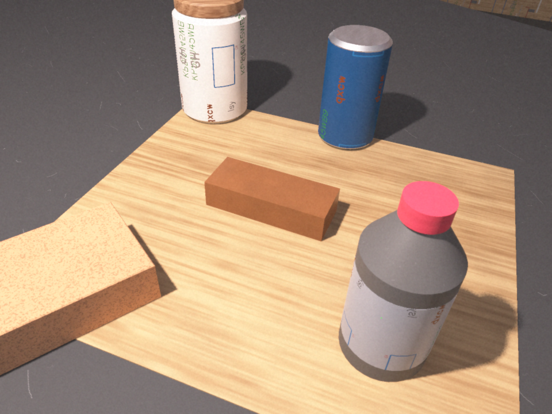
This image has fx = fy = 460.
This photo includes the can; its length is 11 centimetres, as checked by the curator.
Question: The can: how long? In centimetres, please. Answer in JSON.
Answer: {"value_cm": 11}

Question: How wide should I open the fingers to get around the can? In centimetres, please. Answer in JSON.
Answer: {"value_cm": 5.3}

